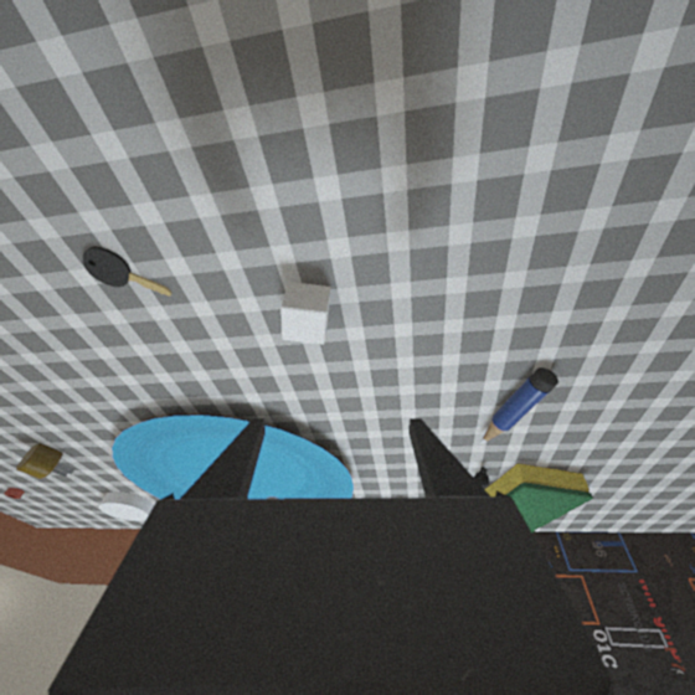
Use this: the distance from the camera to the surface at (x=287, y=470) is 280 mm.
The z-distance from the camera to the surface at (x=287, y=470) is 280 mm.
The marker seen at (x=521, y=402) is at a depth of 189 mm.
